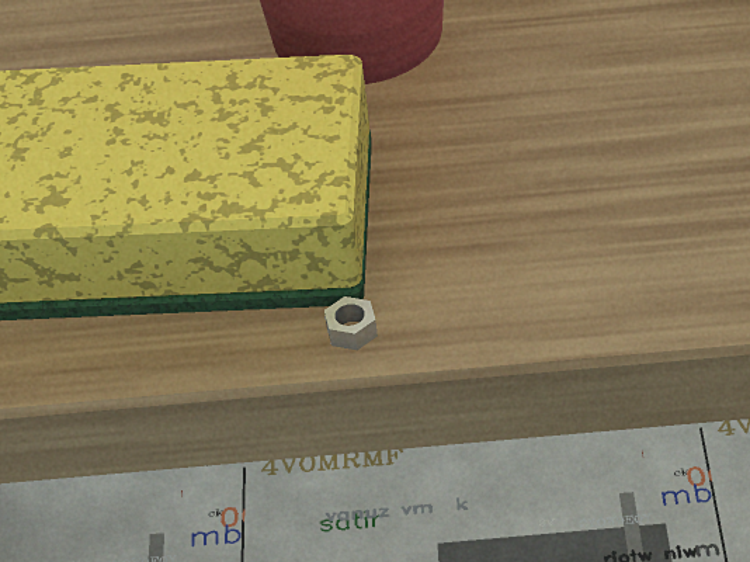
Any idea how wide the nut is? About 13 mm across.
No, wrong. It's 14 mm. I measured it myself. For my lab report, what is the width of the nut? 14 mm
